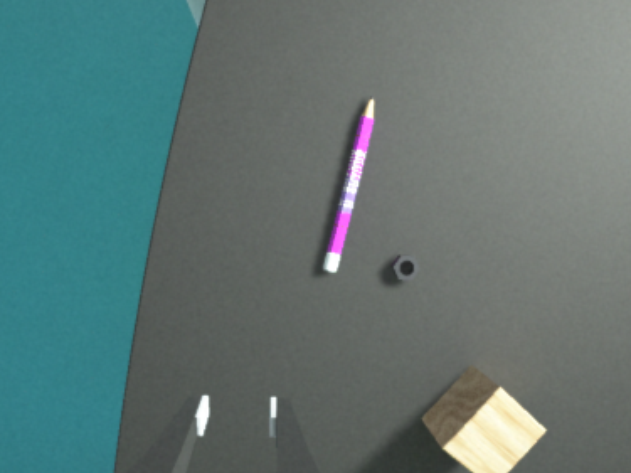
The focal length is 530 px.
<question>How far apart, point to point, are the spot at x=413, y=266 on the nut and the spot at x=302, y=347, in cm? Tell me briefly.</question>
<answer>Looks like 9.3 centimetres.</answer>
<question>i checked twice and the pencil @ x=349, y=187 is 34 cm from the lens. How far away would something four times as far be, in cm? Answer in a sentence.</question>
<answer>That comes to 136 centimetres.</answer>
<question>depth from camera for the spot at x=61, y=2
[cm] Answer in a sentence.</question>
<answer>That's 98.6 centimetres.</answer>
